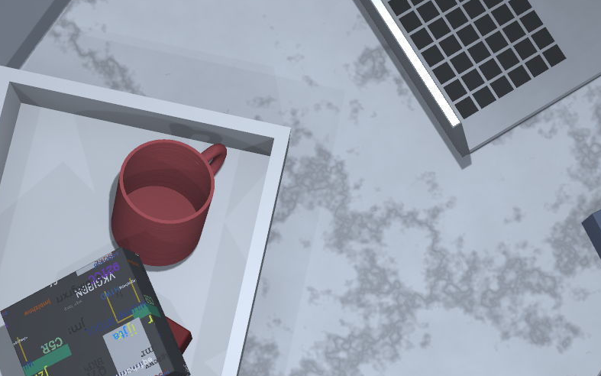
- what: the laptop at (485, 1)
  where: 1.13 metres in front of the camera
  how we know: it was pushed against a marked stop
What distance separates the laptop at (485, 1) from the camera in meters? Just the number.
1.13

